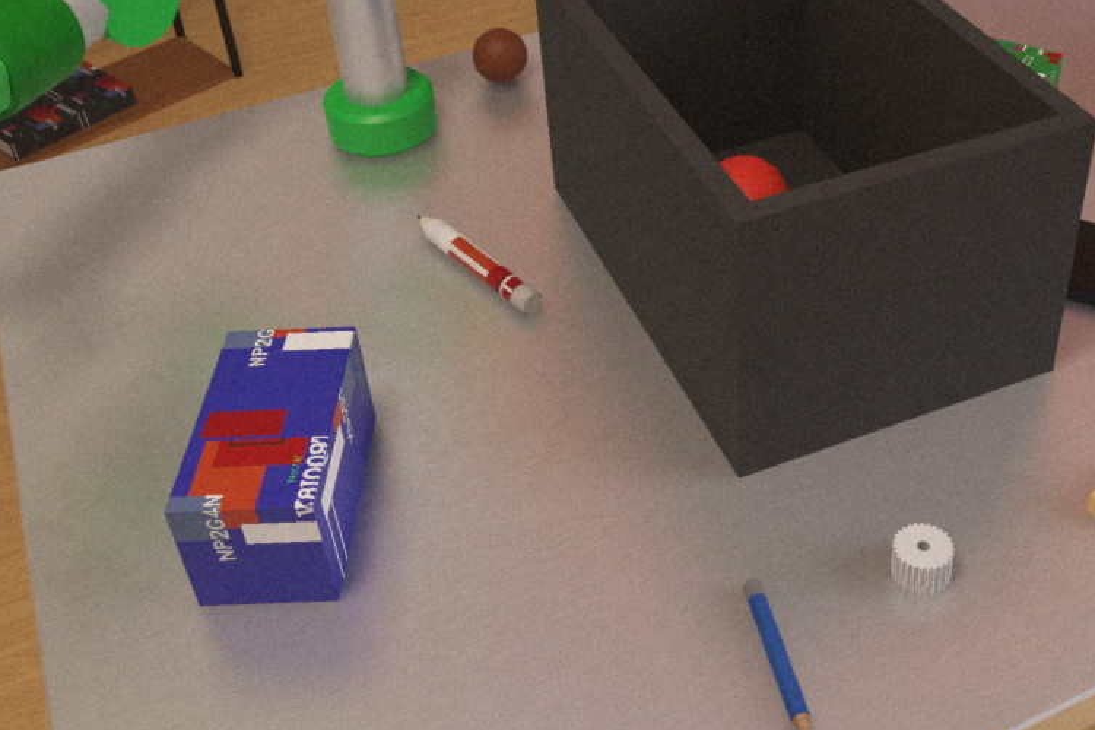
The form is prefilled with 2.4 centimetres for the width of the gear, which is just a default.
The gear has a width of 2.8 centimetres.
